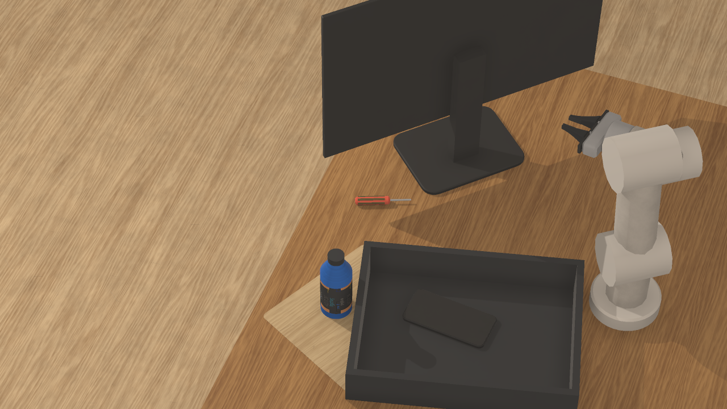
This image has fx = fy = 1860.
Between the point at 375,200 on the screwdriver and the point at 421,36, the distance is 0.4m.
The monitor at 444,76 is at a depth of 3.5m.
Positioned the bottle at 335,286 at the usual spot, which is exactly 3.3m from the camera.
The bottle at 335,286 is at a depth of 3.3m.
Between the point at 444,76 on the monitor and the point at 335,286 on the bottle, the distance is 0.5m.
